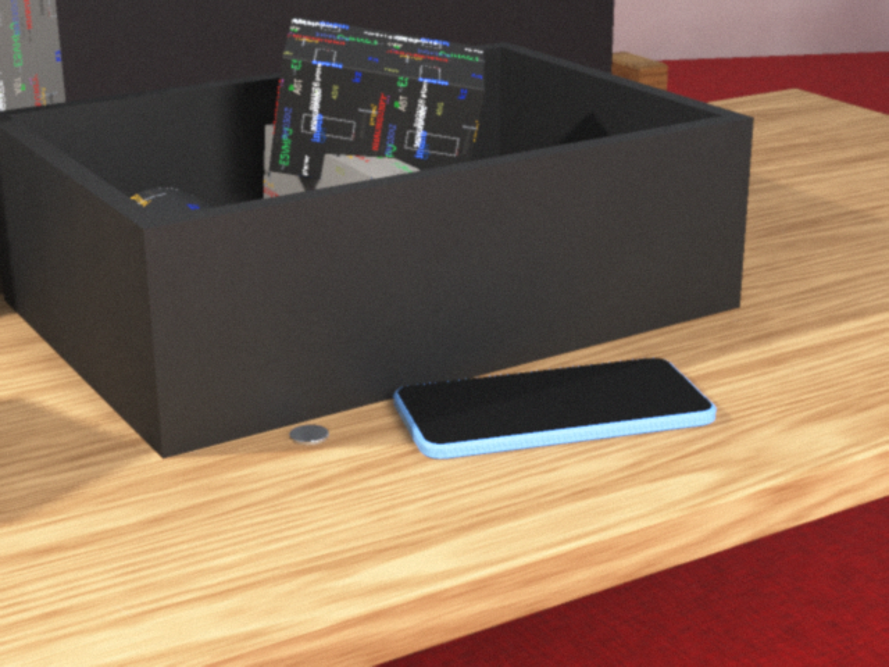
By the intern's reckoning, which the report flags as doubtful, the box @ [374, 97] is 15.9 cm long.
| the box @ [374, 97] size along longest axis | 12 cm |
